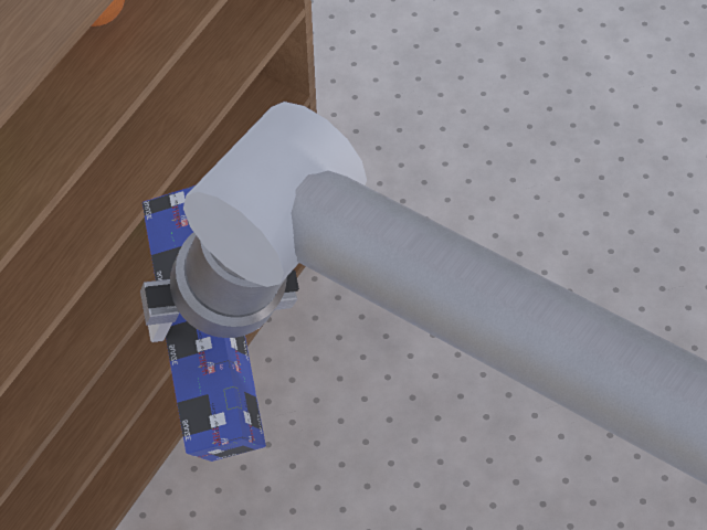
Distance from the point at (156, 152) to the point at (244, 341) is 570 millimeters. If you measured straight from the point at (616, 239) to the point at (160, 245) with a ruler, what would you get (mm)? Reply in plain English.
Straight line: 1142 millimeters.
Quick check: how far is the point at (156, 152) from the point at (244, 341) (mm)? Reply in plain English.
570 millimeters
